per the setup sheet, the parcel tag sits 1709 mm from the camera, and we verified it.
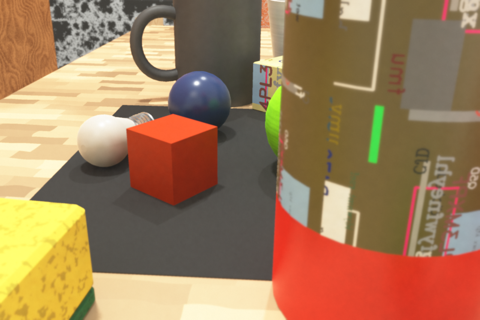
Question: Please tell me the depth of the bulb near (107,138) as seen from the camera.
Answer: About 273 mm.

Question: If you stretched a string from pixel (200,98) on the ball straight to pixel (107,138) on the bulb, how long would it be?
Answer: About 71 mm.

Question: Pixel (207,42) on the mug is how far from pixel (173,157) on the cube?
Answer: About 172 mm.

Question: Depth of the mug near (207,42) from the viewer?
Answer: About 385 mm.

